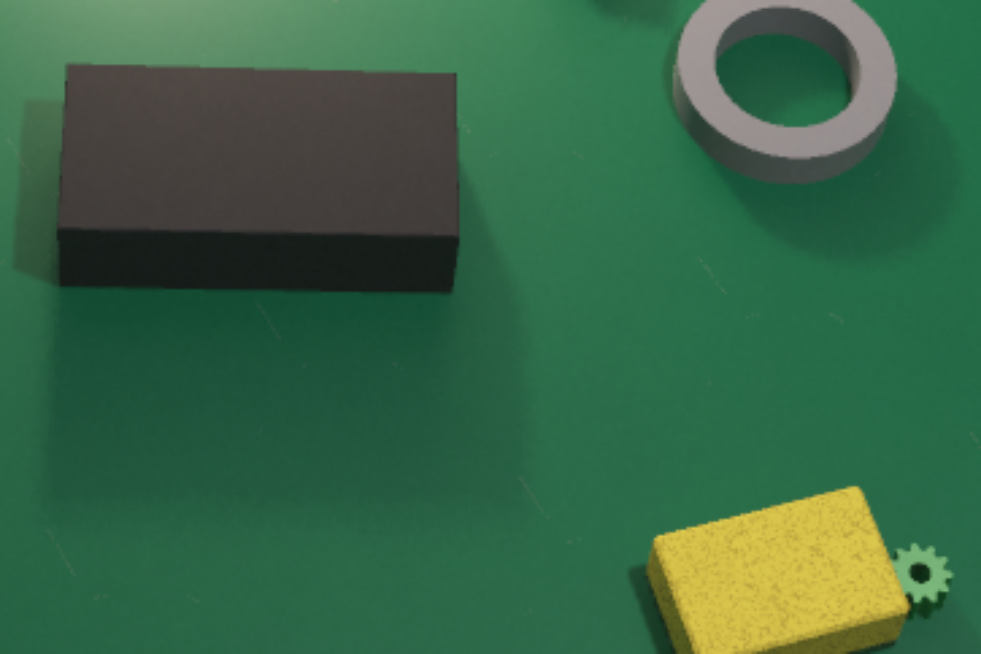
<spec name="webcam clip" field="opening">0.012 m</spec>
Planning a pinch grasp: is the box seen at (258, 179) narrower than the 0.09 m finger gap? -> No.
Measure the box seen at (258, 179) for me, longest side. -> 0.19 m.
